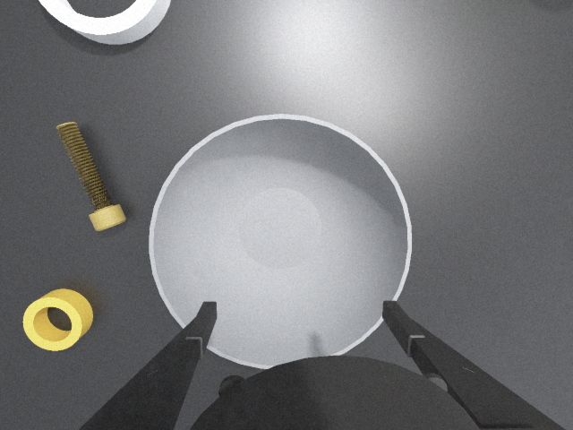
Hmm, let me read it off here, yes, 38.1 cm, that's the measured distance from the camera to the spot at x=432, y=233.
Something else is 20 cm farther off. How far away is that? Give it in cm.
58.1 cm

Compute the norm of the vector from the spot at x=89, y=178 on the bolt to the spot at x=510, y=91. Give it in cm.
42.9 cm

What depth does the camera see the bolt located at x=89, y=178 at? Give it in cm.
33.7 cm

